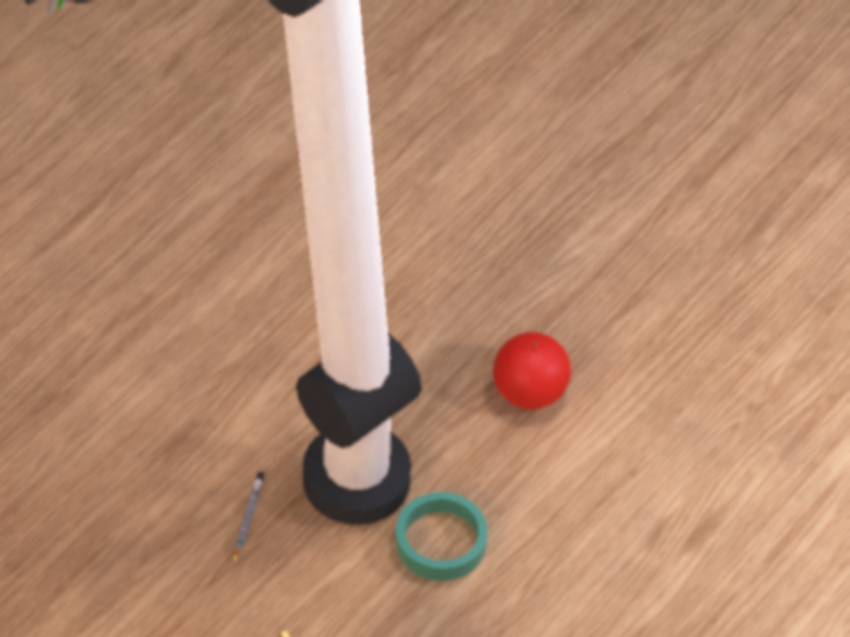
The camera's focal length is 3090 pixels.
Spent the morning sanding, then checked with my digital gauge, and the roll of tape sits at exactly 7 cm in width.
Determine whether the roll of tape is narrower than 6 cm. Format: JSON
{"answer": false}

